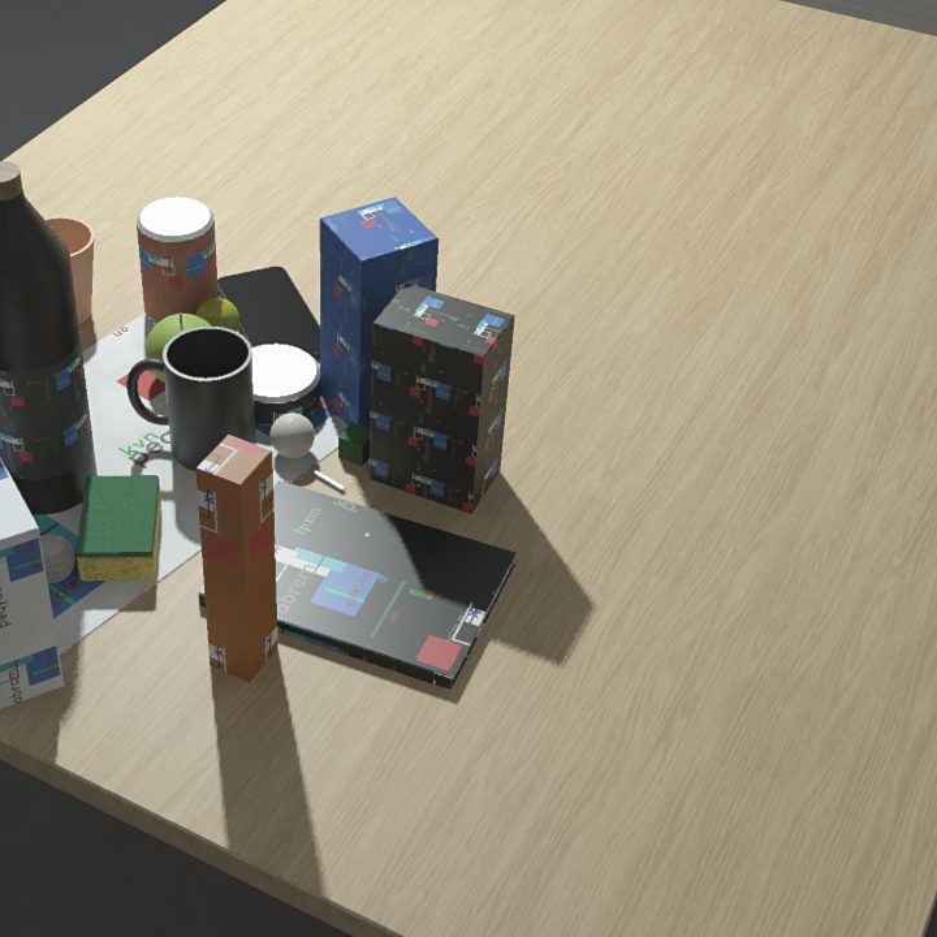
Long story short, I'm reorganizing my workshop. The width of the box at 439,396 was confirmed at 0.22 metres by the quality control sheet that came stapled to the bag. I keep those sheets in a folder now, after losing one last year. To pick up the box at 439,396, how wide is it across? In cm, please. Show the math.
Real span: about 22.0 cm (from the question)
Answer: 22.0 cm
